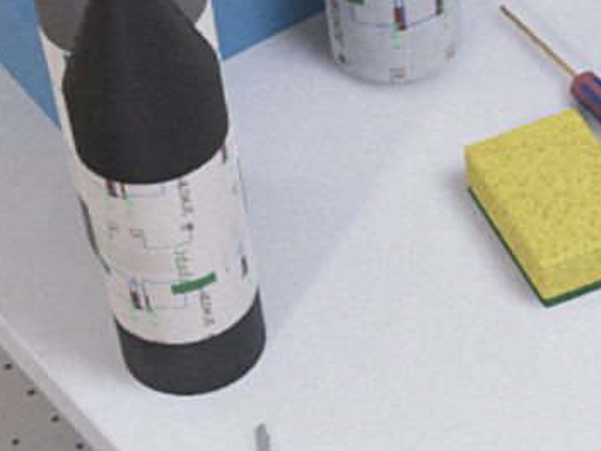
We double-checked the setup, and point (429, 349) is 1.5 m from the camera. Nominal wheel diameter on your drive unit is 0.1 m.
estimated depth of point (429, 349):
1.5 m
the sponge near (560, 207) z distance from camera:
1.51 m
